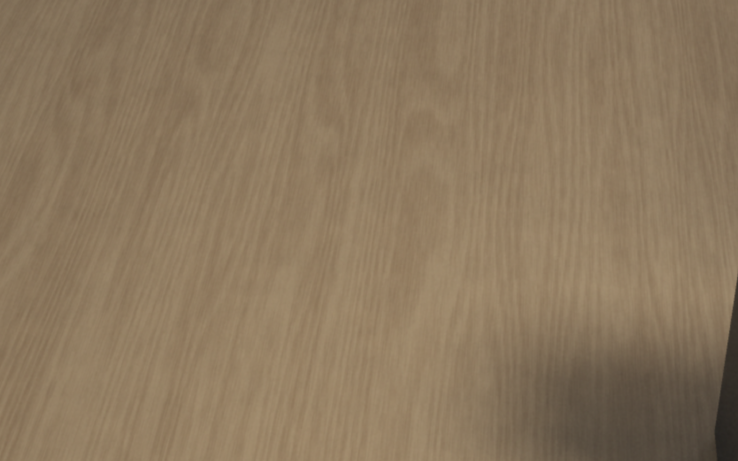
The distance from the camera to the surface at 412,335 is 2.1m.
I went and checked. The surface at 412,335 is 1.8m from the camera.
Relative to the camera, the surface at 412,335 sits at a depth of 1.8m.
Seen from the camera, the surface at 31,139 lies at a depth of 2.1m.
